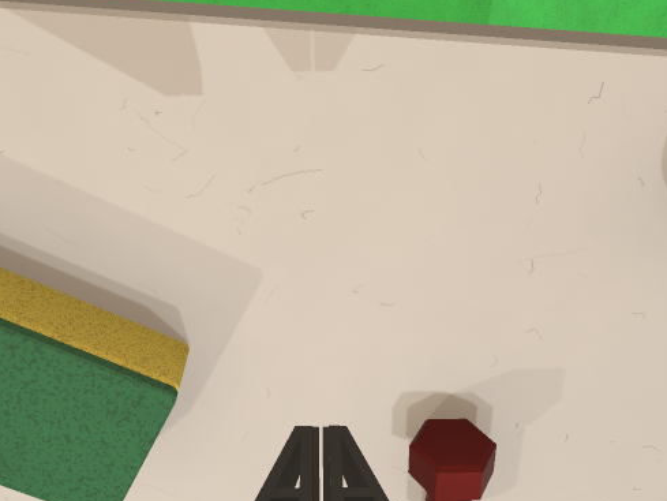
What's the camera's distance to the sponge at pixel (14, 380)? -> Maybe 0.26 m.
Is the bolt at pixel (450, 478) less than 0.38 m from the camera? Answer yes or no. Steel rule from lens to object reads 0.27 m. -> yes
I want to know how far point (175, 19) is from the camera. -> 0.22 m from the camera.
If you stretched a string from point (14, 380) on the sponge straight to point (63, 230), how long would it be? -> 0.05 m
